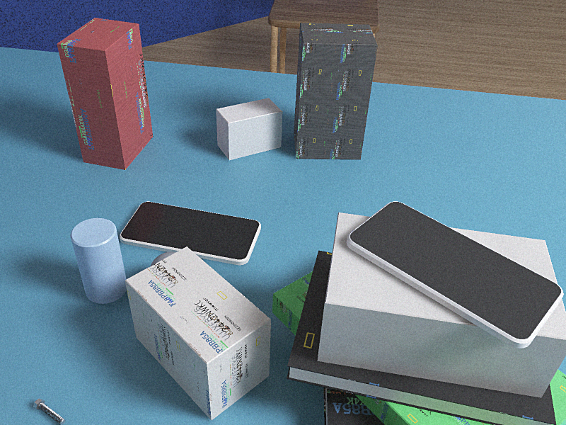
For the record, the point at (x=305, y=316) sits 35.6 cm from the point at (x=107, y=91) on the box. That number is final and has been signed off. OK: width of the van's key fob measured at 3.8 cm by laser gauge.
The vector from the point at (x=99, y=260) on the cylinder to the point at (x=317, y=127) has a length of 32.3 cm.
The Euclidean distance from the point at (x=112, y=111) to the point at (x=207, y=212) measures 16.1 cm.
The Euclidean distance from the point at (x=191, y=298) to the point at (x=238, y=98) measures 47.3 cm.
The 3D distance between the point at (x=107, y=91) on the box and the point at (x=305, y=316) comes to 35.6 cm.
